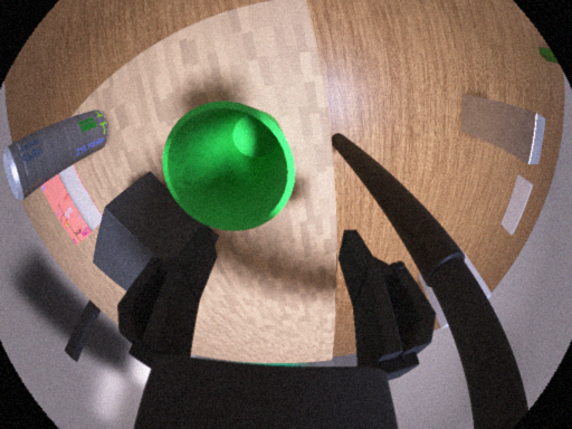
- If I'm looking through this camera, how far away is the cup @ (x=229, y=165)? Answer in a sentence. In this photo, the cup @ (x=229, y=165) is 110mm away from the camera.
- You said it's 110mm.
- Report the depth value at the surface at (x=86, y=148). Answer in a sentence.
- The depth is 92mm.
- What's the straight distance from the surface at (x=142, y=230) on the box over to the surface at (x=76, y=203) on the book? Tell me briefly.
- 148mm
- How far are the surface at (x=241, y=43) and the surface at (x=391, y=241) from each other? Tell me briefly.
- 1277mm
